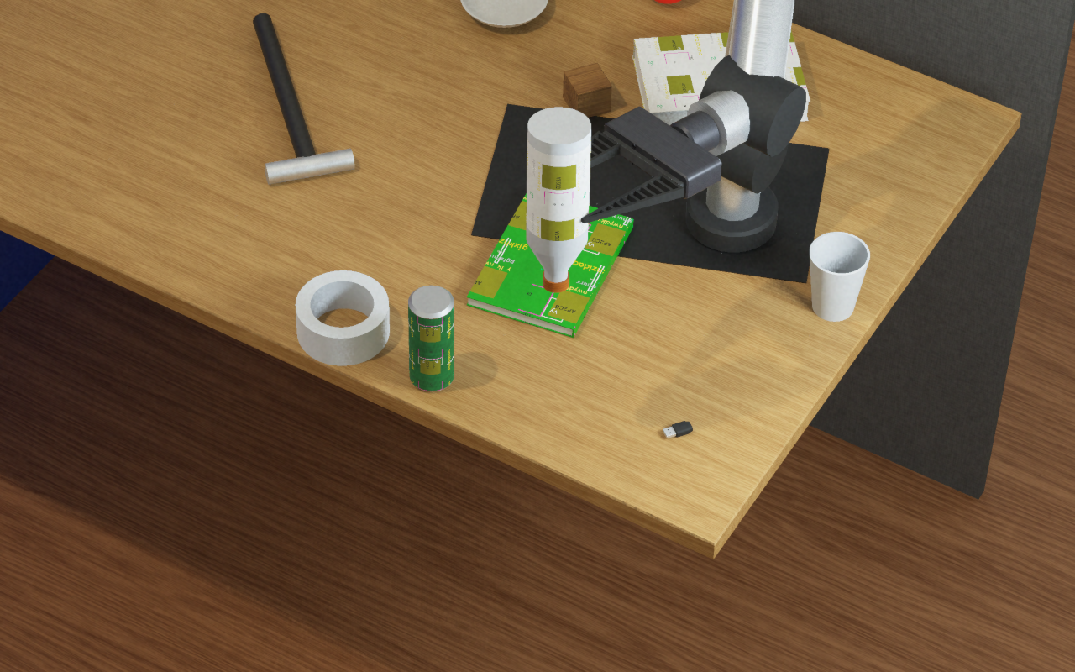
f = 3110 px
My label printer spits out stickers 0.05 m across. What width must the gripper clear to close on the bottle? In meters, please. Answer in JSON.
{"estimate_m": 0.07}

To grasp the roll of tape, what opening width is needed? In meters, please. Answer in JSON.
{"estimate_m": 0.11}

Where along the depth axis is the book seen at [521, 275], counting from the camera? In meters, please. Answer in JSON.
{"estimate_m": 3.78}

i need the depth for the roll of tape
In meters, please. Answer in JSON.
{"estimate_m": 3.74}

